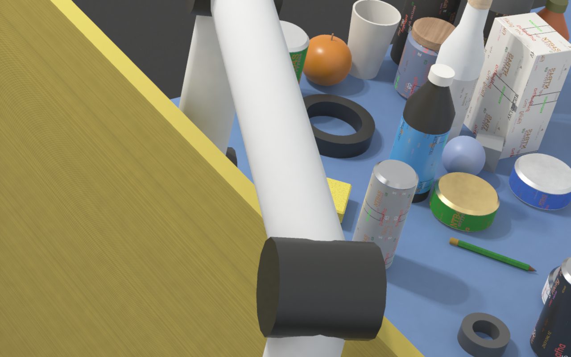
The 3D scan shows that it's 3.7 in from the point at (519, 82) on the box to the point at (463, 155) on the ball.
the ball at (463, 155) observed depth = 51.8 in.
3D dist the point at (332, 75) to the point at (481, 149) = 7 in.
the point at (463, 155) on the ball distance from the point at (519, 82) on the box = 3.7 in.
